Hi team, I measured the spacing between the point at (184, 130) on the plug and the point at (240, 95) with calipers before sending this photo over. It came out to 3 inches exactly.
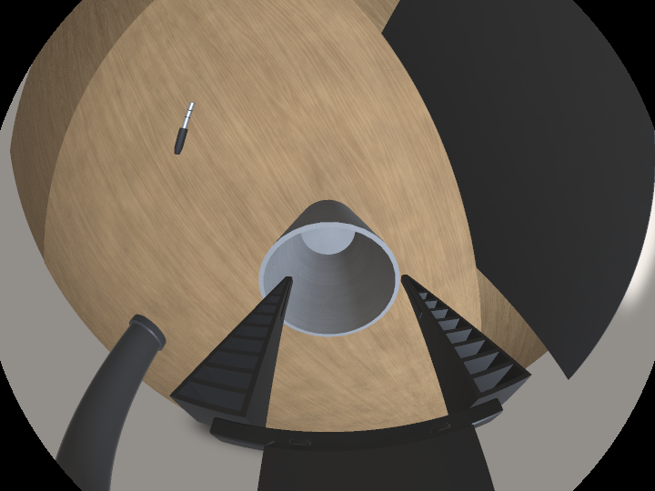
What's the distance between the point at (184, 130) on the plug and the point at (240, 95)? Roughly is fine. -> 3 inches
